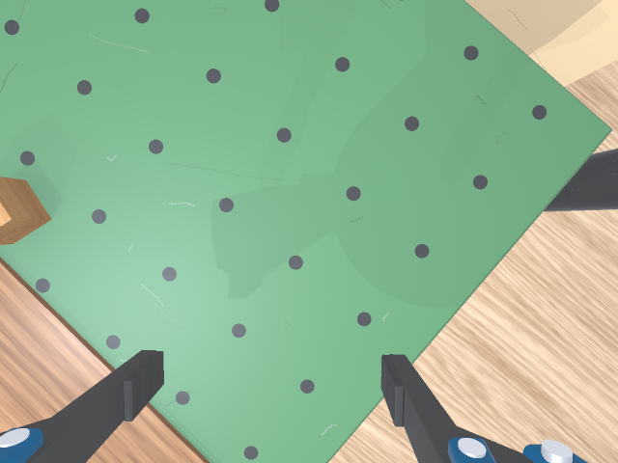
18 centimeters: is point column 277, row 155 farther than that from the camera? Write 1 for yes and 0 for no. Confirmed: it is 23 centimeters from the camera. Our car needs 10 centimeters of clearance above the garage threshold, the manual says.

1.

